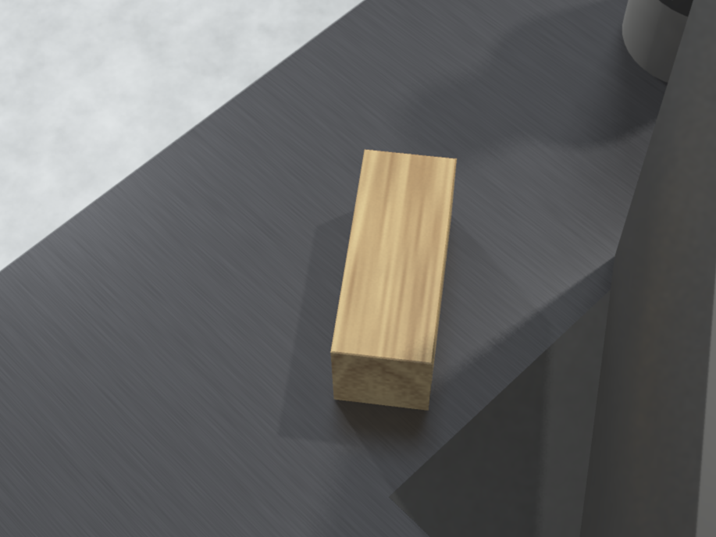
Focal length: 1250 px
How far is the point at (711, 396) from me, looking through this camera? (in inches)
8.8
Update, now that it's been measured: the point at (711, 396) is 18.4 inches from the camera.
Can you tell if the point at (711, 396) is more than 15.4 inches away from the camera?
yes
